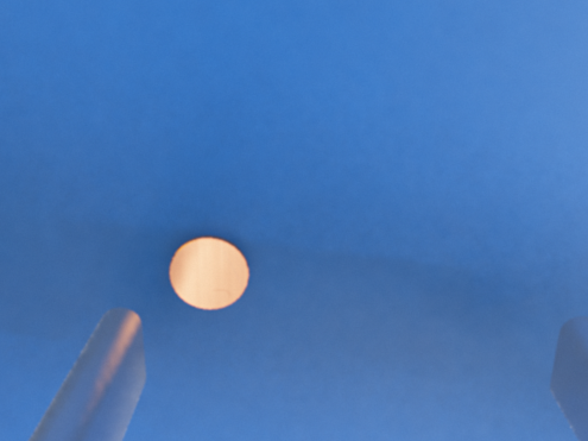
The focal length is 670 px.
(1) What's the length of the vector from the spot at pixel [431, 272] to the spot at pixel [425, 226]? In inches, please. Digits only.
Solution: 0.5
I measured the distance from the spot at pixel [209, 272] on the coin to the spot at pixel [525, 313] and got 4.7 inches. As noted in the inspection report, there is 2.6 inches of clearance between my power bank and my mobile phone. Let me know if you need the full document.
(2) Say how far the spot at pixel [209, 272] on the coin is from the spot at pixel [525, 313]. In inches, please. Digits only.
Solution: 4.7
